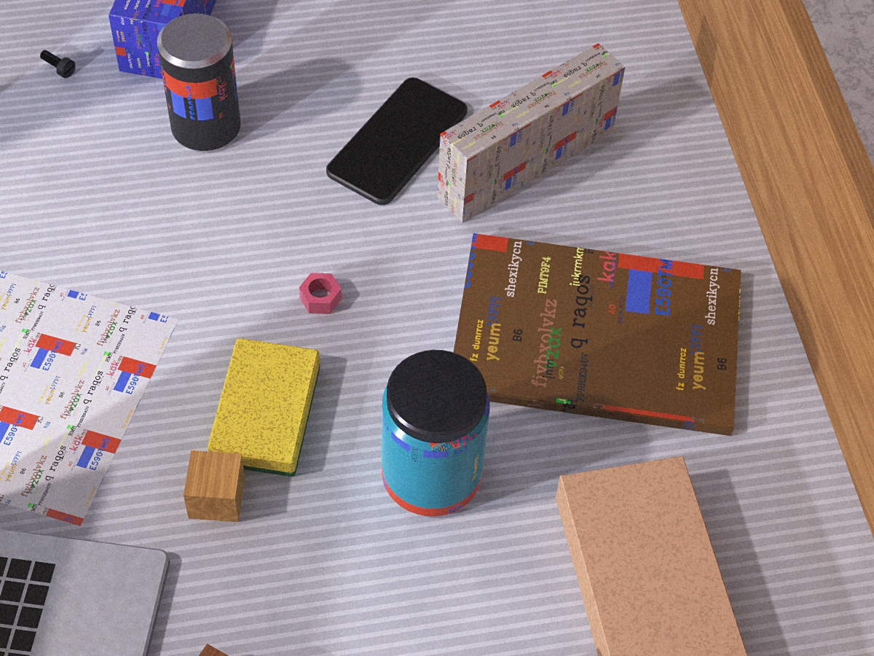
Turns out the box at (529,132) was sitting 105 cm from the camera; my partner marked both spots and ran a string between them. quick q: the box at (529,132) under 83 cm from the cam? no
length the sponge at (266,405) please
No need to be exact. 8 cm
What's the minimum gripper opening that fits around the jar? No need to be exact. 6 cm
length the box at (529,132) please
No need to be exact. 15 cm
